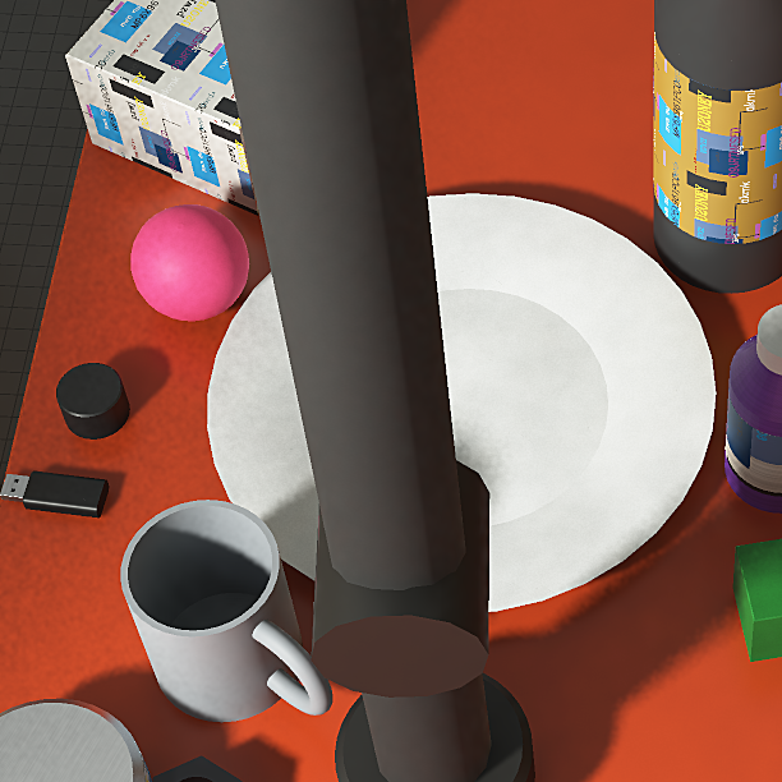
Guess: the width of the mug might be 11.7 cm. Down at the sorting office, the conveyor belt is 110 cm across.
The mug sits 105.7 cm from the camera.
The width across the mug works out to 6.4 cm.
